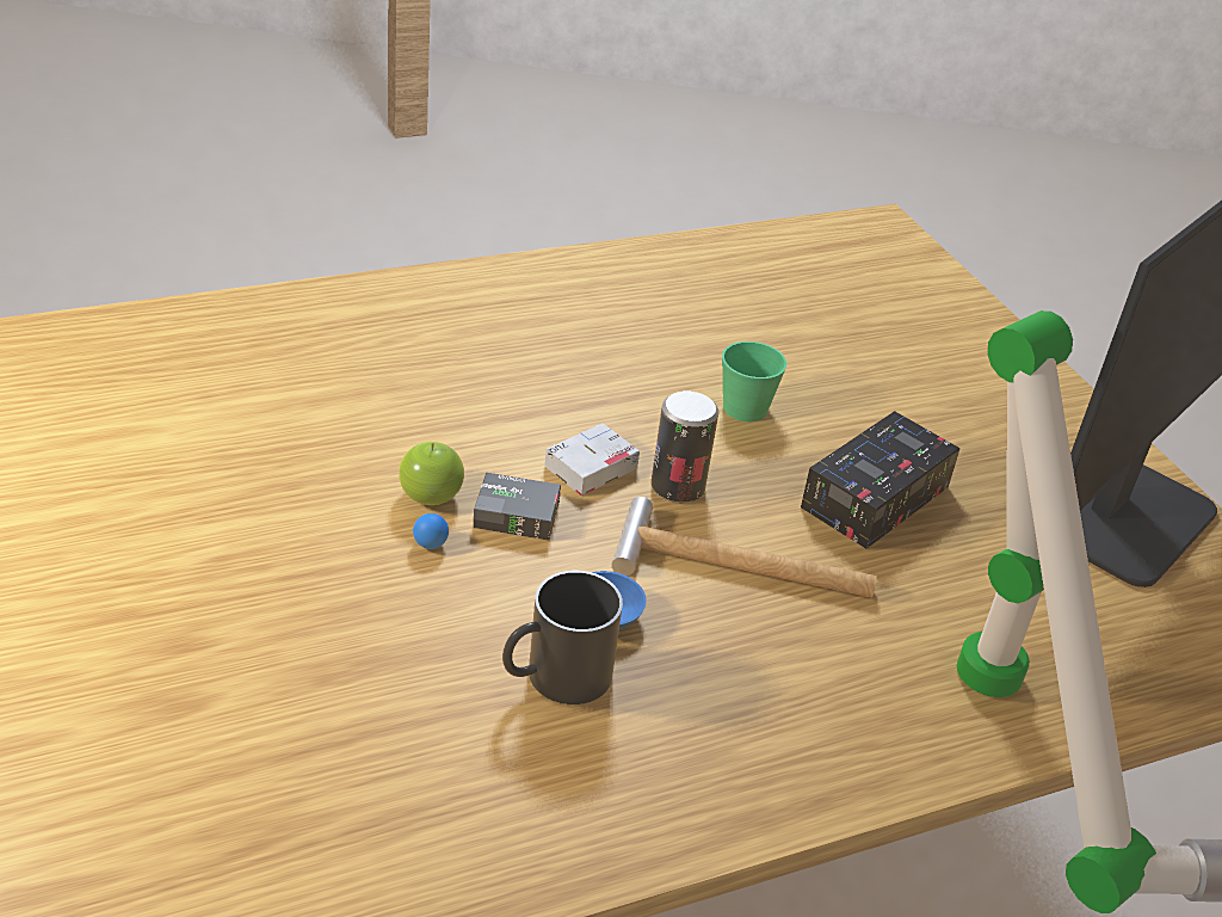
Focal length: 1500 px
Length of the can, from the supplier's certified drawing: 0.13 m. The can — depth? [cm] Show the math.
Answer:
True size = 13.0 cm (as stated)
Endpoints: (676, 502), (692, 392)
Apparent size = √((692 − 676)² + (502 − 392)²) = 111 px
Distance = focal length × true size ÷ apparent size = 1500 × 13.0 ÷ 111 = 175.7 cm
